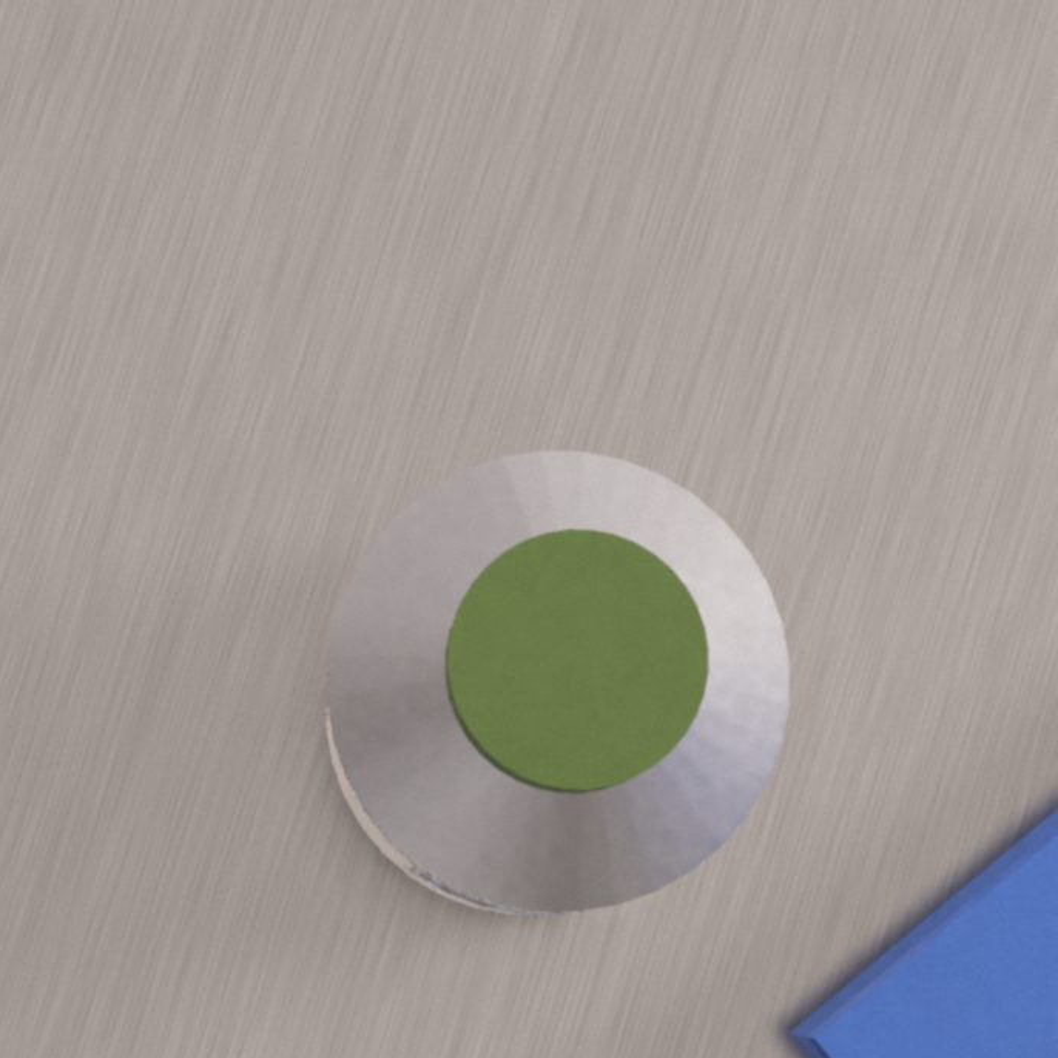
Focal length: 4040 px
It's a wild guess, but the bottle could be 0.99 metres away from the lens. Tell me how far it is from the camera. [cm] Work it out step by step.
True span ≈ 5.7 cm
Edges: (327, 682), (788, 682)
Apparent span = 788 - 327 = 461 px
Depth = focal length * true span / apparent span = 4040 * 5.7 / 461 = 50.0 cm
